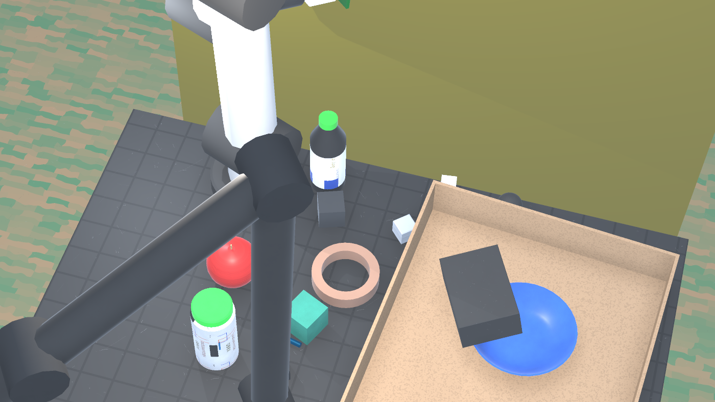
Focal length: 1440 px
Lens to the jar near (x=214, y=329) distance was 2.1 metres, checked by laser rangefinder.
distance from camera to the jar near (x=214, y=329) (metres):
2.1
